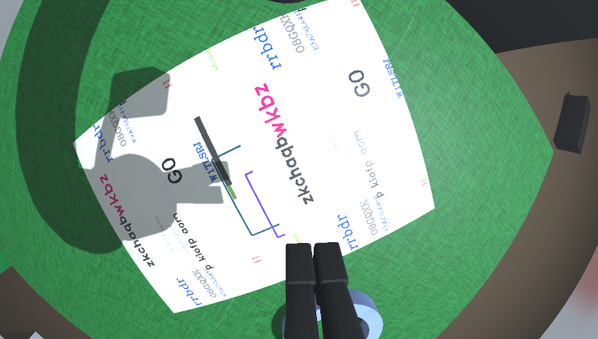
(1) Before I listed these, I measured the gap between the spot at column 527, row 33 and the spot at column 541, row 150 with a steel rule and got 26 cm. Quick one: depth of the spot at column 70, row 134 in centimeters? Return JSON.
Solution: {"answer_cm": 14}
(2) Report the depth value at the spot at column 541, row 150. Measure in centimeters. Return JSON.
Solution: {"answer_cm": 18}
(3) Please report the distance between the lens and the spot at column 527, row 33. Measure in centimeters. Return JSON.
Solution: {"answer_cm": 25}
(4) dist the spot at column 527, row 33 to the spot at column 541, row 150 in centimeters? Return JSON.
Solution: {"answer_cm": 26}
